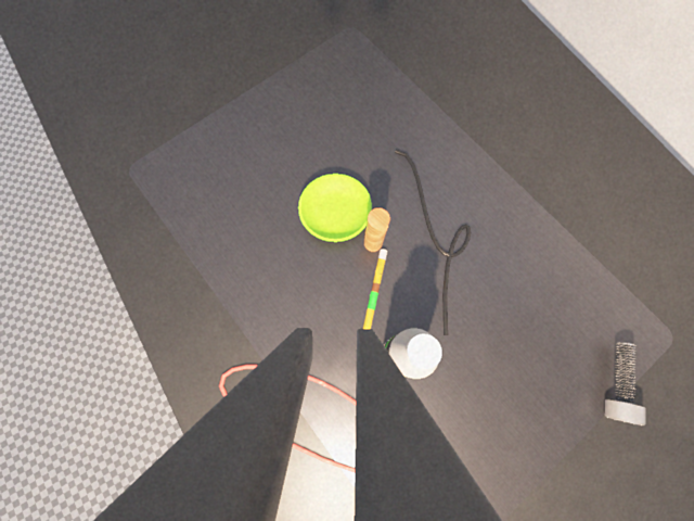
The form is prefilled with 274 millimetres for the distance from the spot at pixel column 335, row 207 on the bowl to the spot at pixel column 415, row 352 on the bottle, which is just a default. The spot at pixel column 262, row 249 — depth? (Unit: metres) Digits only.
0.496
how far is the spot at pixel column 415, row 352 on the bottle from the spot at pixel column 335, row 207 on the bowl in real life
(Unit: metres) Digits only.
0.256
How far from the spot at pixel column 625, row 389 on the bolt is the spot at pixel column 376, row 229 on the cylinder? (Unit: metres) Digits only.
0.348
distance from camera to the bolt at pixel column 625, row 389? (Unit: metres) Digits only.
0.424
